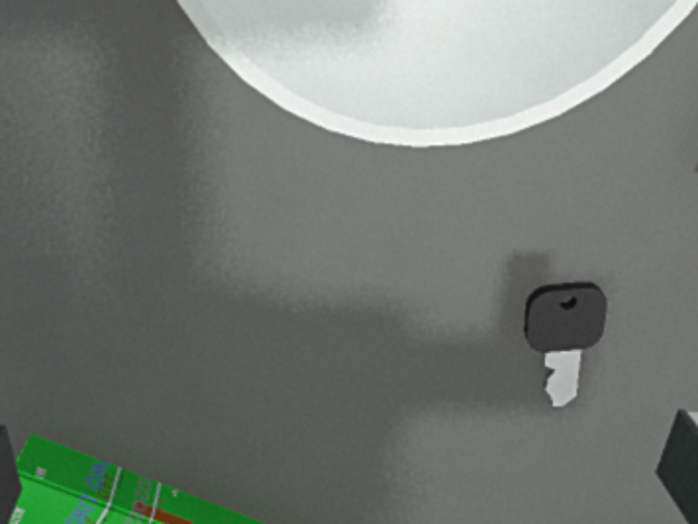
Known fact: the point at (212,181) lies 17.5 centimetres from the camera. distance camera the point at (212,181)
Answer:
That's 17.5 centimetres.
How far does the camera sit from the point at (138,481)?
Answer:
That's 22.7 centimetres.
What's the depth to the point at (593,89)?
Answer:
The depth is 13.8 centimetres.
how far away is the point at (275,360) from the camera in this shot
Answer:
20.7 centimetres from the camera.
